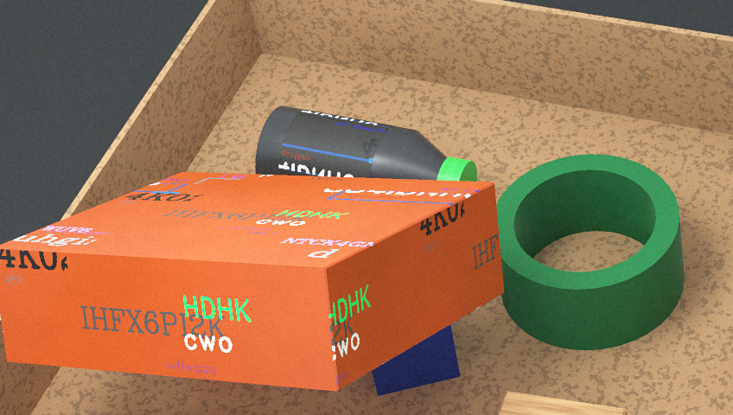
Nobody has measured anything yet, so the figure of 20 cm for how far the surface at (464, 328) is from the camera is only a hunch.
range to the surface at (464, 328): 127.6 cm
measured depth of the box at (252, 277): 106.7 cm
